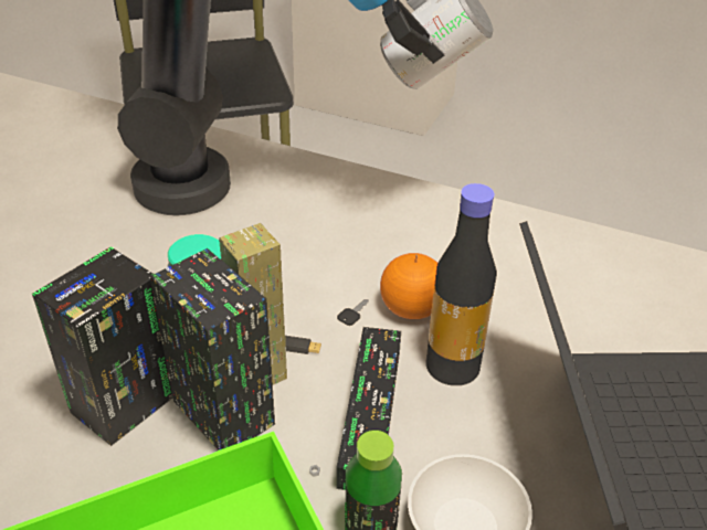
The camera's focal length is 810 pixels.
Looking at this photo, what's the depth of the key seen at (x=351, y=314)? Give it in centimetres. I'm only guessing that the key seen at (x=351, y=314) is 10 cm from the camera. 94.6 cm
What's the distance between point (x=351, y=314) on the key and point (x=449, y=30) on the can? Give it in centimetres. 33.6 cm
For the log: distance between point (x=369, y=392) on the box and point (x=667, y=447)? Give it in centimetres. 29.7 cm
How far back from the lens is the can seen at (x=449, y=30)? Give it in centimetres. 87.8 cm
